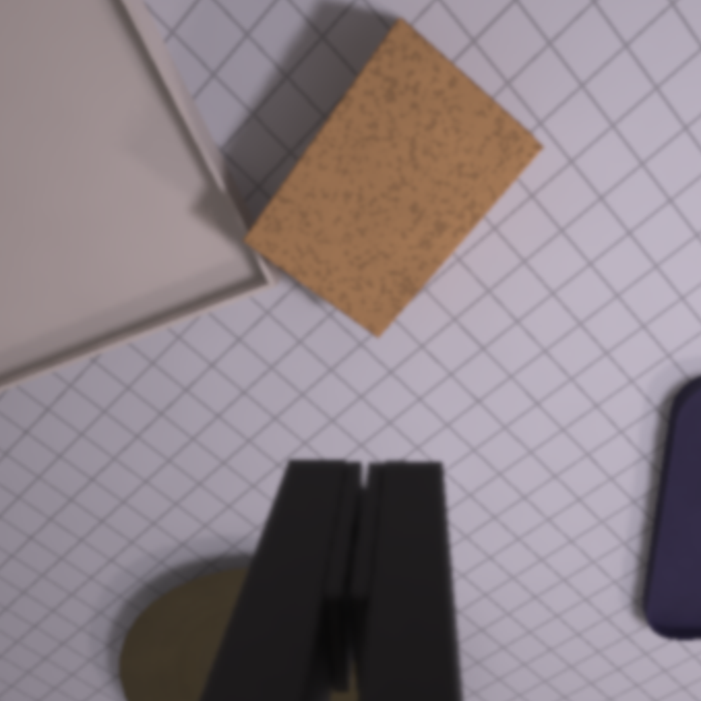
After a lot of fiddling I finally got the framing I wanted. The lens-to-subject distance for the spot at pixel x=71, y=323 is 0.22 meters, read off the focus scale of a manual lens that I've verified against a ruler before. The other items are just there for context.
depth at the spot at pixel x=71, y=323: 0.22 meters
